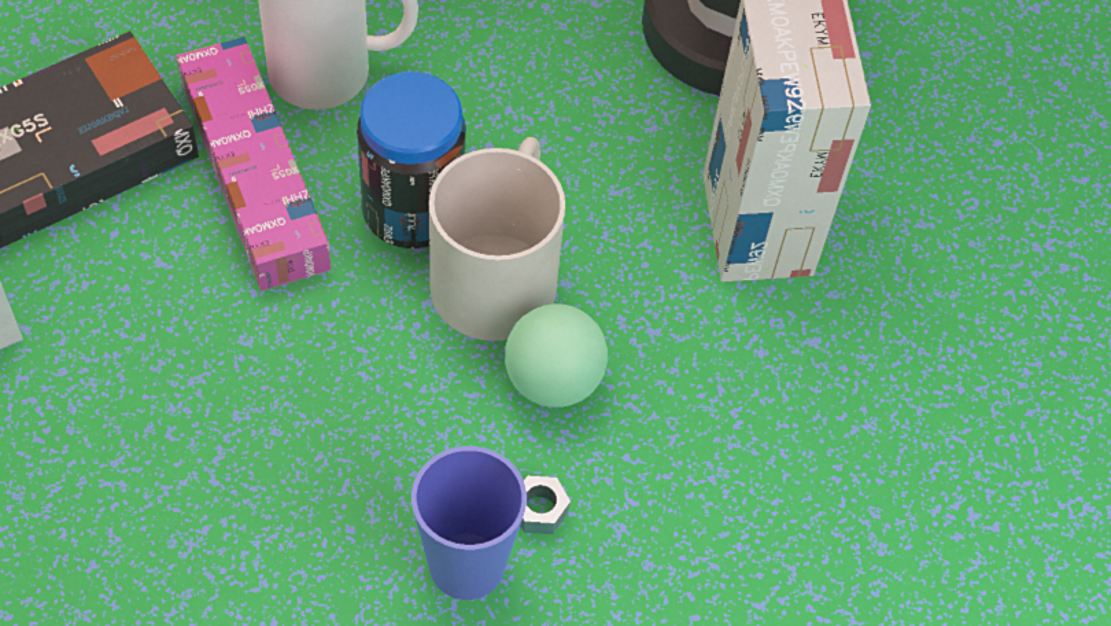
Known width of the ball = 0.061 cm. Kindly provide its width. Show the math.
0.061 cm can't be right, so I'll go by the picture.
Depth ≈ 114.4 cm
Edges: (505, 356), (606, 356)
Apparent size = 606 - 505 = 101 px
Focal length ≈ 1790 px
Actual size = depth · apparent size / focal length = 114.4 · 101 / 1790 = 6.5 cm
